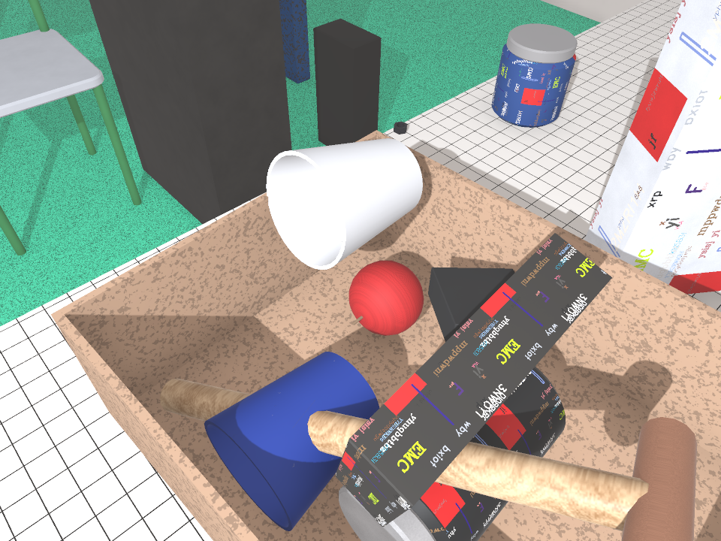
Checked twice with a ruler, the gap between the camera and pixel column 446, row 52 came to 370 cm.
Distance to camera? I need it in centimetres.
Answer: 370 cm
